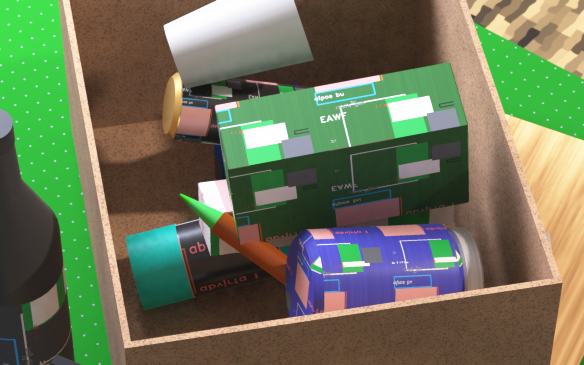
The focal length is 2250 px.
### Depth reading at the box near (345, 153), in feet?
5.2 feet

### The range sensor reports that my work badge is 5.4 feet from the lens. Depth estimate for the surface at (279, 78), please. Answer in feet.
6.3 feet

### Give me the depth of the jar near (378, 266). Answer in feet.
5.2 feet

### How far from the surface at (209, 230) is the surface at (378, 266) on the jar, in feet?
0.5 feet

